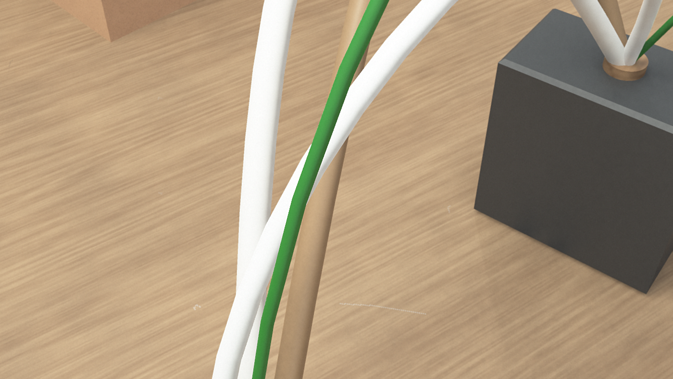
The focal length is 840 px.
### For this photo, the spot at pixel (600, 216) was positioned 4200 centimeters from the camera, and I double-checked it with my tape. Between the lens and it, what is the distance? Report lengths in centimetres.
Roughly 39.2 centimeters. The 4200 centimeters figure must have the wrong number or unit.

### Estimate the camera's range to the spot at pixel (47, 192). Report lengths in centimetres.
45.5 centimeters

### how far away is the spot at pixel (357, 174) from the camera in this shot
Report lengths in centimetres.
46.5 centimeters

